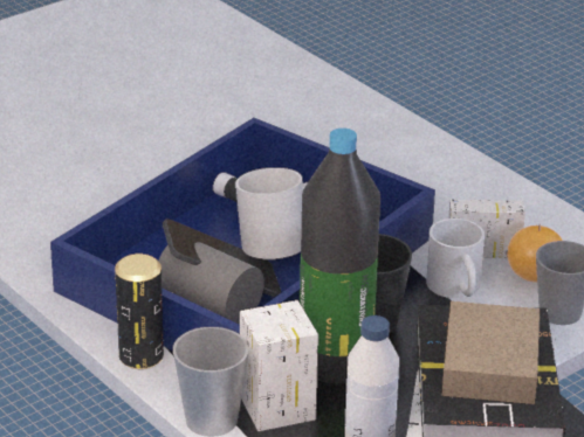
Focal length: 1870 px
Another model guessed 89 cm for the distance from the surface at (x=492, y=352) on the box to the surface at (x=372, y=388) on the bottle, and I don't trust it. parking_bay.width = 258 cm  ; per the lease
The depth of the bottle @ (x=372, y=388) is 204 cm.
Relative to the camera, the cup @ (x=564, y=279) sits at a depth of 225 cm.
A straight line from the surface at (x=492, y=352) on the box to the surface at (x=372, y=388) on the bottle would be 16 cm long.
